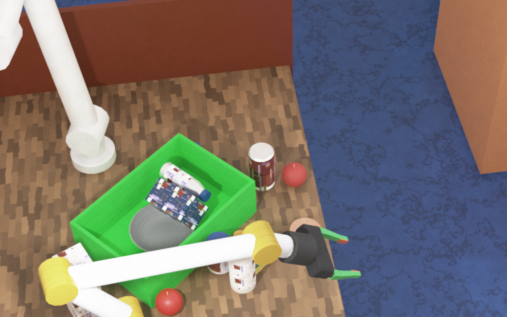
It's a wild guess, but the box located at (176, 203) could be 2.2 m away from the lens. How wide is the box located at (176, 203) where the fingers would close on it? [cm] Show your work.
Depth ≈ 233.5 cm
Edges: (169, 216), (184, 190)
Apparent size = √((184 - 169)² + (216 - 190)²) = 30 px
Focal length ≈ 970 px
Physical size = depth · apparent size / focal length = 233.5 · 30 / 970 = 7.2 cm
